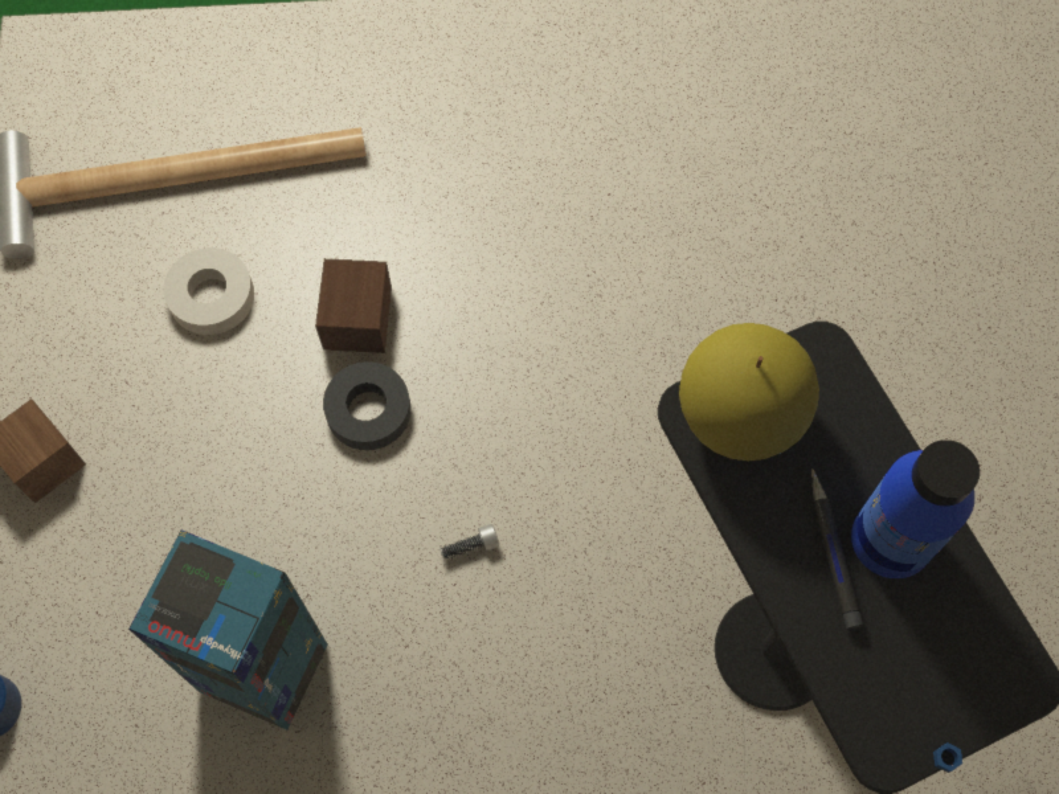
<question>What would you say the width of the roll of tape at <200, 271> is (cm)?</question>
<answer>7</answer>
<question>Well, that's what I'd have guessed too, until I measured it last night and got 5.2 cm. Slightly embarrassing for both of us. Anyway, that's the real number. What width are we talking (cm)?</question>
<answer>5.2</answer>
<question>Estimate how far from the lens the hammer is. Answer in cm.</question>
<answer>88.4</answer>
